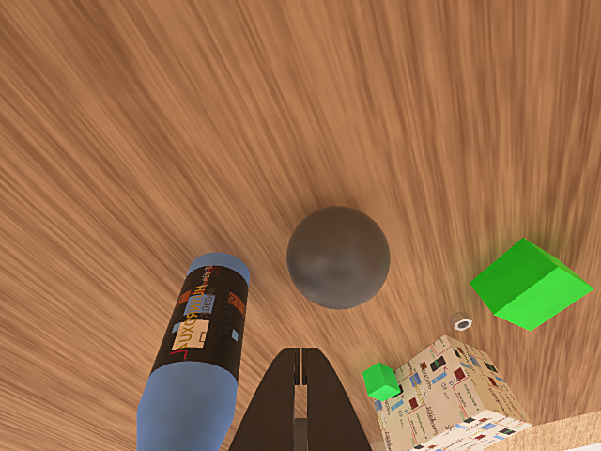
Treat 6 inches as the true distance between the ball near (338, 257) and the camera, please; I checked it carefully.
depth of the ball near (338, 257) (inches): 6
